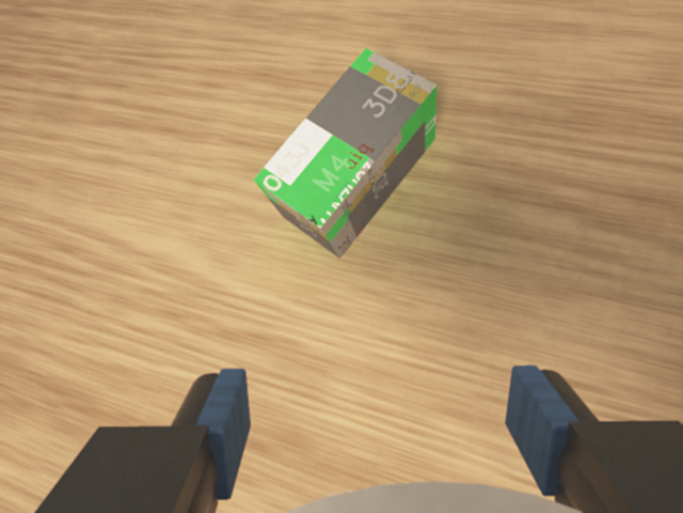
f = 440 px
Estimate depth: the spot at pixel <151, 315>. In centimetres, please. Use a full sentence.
The distance between the lens and the spot at pixel <151, 315> is 33.9 cm.
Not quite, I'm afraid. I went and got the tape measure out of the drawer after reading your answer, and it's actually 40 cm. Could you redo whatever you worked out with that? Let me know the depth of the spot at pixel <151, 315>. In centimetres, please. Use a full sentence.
The spot at pixel <151, 315> has a depth from the camera of 40 cm.
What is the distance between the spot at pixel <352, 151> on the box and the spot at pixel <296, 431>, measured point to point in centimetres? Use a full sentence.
Going straight from the spot at pixel <352, 151> on the box to the spot at pixel <296, 431> covers 21.9 cm.
